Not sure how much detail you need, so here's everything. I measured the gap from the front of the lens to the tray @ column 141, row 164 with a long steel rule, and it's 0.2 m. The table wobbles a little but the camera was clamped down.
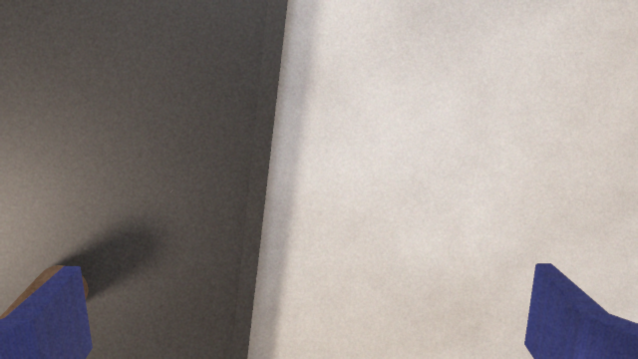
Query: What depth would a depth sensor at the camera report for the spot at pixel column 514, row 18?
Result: 0.193 m
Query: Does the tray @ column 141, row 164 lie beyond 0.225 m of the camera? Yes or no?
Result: no
